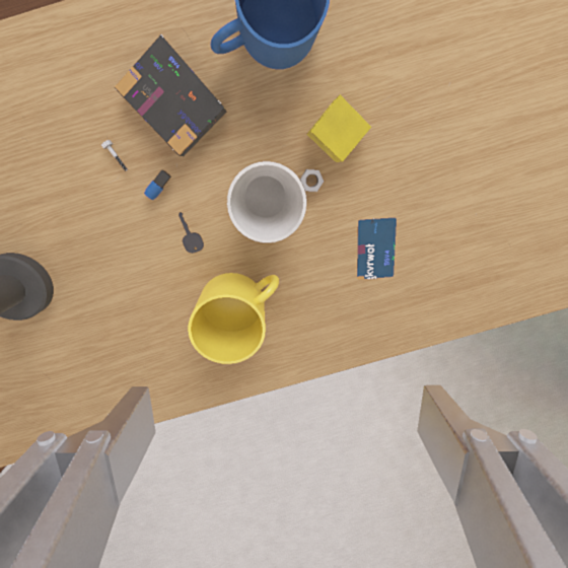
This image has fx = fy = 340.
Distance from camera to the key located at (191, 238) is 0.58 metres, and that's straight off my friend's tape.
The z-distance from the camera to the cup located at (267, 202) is 0.568 metres.
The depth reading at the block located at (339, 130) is 0.501 metres.
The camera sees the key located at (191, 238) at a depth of 0.58 metres.
